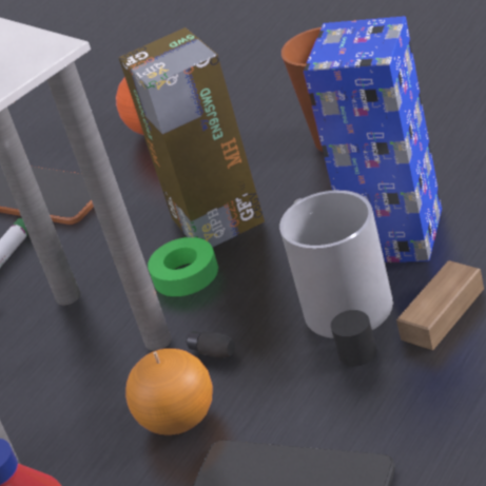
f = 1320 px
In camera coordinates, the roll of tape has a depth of 46.4 inches.
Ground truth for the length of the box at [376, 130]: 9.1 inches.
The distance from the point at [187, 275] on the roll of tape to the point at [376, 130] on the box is 9.7 inches.
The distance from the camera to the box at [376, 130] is 45.8 inches.
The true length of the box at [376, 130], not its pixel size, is 9.1 inches.
